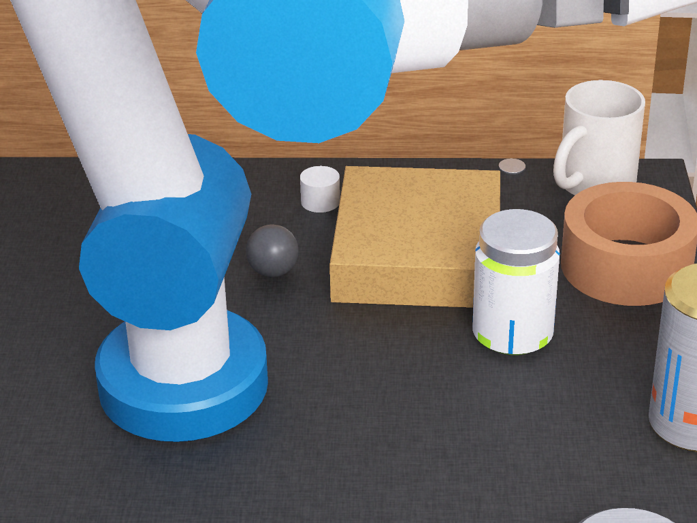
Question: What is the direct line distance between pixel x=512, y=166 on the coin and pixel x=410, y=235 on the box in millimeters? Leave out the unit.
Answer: 190

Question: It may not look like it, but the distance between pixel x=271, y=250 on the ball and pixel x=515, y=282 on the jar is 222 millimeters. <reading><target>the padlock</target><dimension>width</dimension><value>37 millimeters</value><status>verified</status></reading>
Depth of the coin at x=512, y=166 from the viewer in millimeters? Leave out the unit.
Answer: 1452

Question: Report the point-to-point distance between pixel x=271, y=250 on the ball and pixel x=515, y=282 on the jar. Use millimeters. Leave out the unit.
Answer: 222

